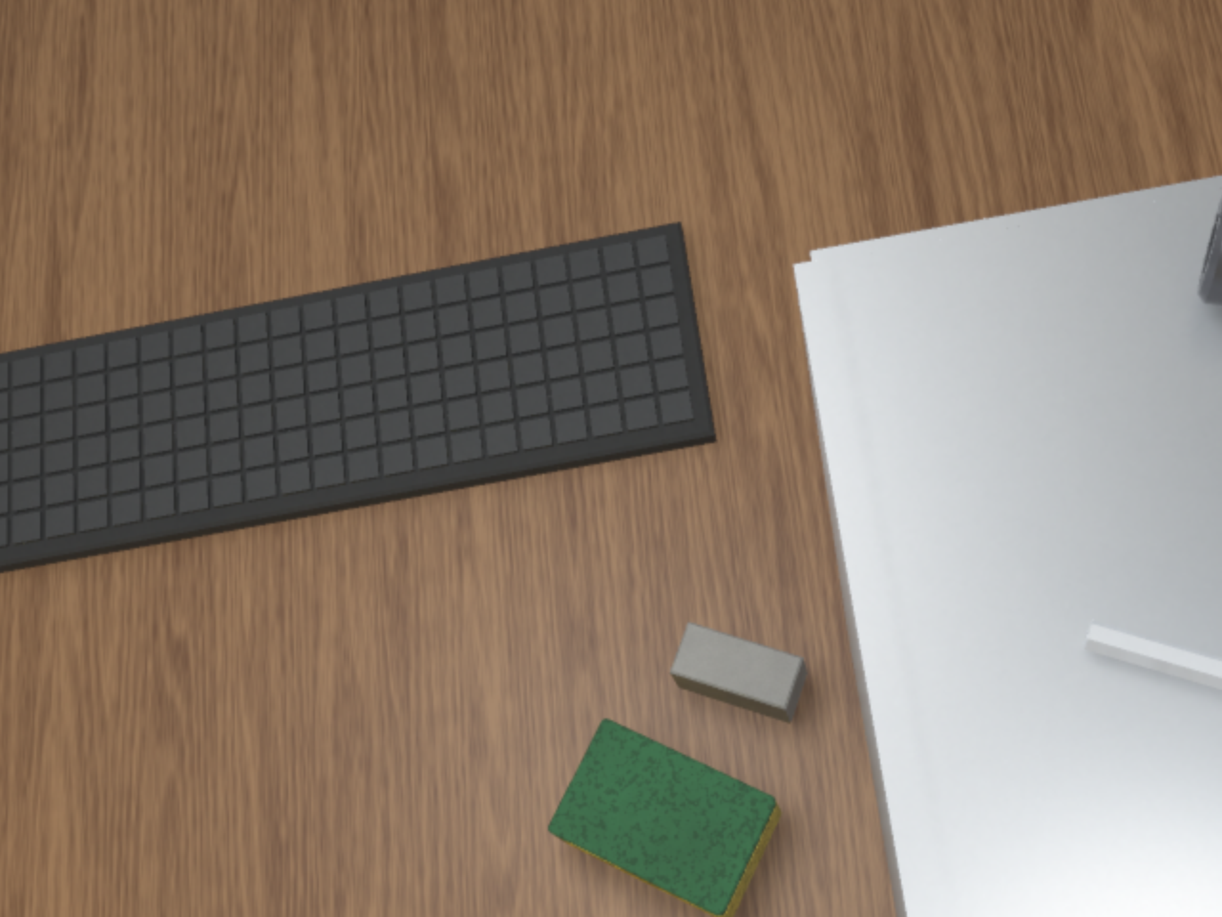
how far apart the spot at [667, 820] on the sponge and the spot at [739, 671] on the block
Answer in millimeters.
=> Approximately 80 mm.
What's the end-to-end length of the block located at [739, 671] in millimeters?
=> Approximately 63 mm.
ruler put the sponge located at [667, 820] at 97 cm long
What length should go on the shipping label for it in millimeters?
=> About 97 mm, going by the photo. Is 97 cm a typo?
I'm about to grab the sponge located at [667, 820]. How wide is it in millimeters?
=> Approximately 61 mm.
